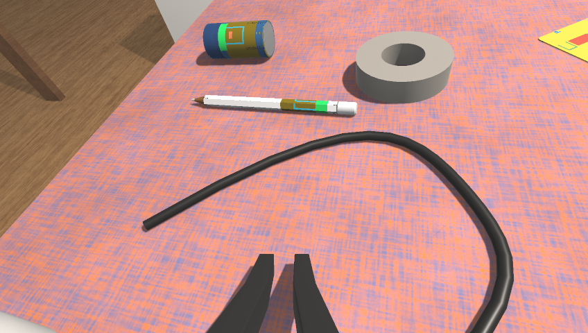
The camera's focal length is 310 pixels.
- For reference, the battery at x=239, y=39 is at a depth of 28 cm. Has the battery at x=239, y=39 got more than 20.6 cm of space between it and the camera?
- yes
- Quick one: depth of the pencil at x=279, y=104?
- 23.7 cm
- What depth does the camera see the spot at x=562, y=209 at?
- 15.5 cm
